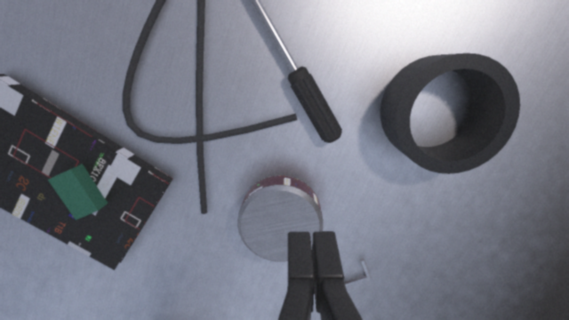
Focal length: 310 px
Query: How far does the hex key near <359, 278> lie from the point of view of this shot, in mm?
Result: Roughly 353 millimetres.
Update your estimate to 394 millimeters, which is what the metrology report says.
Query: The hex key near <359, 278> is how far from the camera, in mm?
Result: 394 millimetres.
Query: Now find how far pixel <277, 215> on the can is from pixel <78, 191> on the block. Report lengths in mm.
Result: Roughly 216 millimetres.
